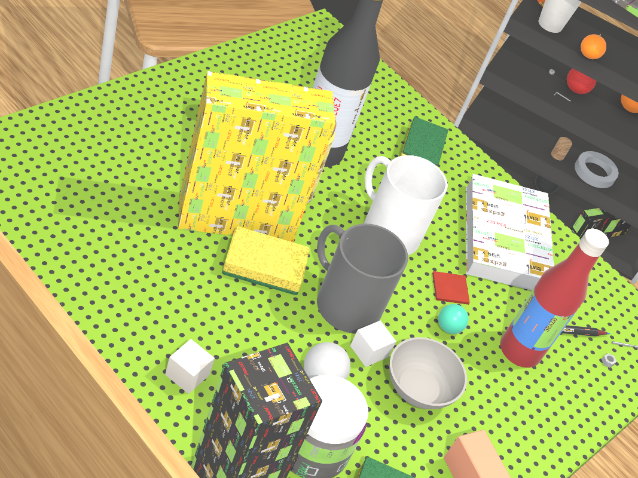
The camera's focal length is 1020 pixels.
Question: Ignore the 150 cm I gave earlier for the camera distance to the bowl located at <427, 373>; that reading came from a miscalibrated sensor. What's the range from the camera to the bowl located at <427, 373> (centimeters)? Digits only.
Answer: 129.6

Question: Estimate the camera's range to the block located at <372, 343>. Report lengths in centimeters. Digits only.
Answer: 126.4

